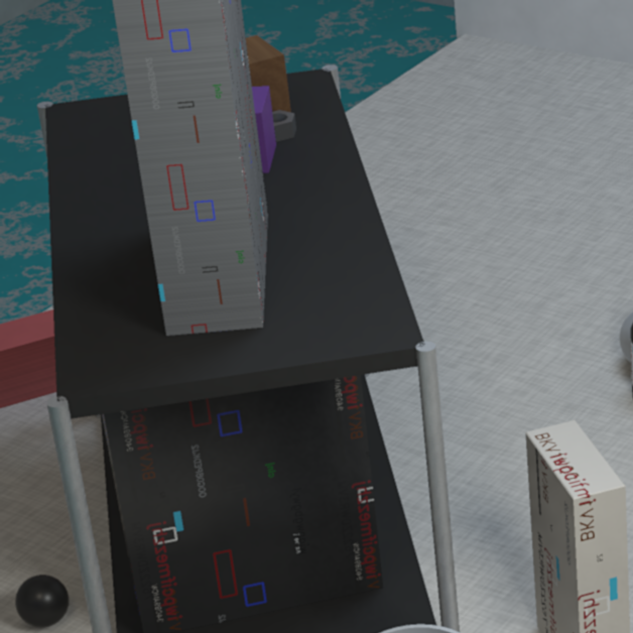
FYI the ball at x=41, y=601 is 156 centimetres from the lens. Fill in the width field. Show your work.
Distance: about 156.0 cm (as stated)
Opposite edges: (15, 601), (69, 601)
Apparent span = 69 - 15 = 54 px
Focal length: about 2110 px
Physical span = distance * apparent span / focal length = 156.0 * 54 / 2110 = 4.0 cm
